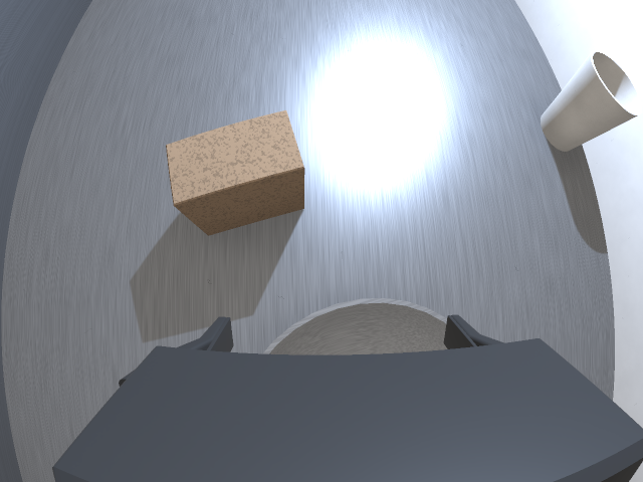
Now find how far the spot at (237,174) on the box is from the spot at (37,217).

25.2 cm

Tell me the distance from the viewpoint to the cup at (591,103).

21.5 cm

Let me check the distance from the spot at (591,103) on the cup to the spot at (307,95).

27.6 cm

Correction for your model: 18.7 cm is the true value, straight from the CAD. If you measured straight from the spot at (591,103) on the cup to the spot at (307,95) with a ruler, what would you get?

18.7 cm

